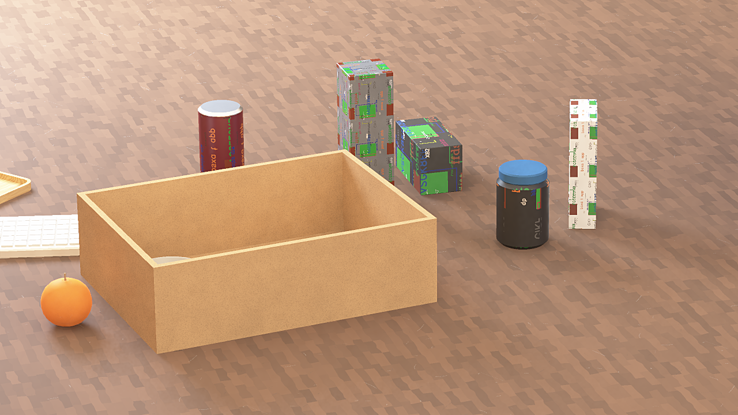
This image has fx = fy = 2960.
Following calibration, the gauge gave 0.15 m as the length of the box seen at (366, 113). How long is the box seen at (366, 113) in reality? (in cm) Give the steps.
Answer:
Real span = 15.0 cm (as stated)
Answer: 15.0 cm
